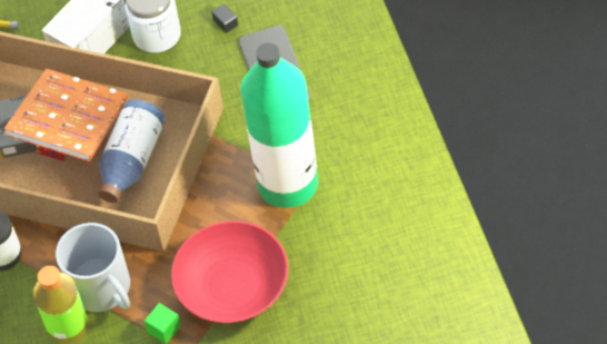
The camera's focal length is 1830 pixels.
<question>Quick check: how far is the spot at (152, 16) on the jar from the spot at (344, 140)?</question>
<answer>Close to 34 centimeters.</answer>
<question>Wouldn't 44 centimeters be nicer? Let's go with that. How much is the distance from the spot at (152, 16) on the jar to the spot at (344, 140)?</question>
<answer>Roughly 34 centimeters in a straight line.</answer>
